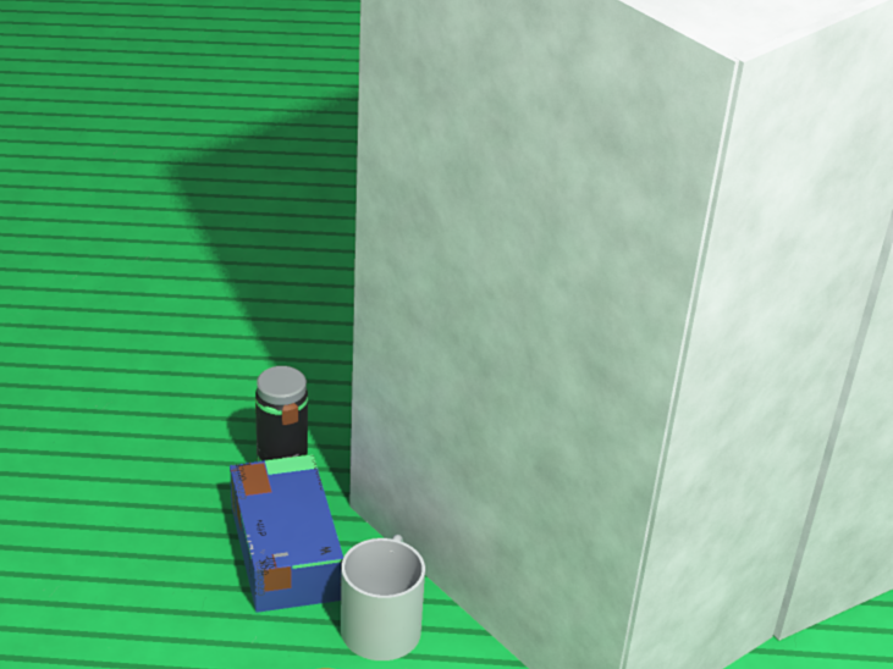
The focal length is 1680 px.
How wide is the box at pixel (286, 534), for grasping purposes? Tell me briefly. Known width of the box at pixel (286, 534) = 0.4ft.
In reality, the box at pixel (286, 534) is 0.4ft wide.
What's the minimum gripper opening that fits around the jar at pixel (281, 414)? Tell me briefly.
For the jar at pixel (281, 414), the width is 0.2ft.
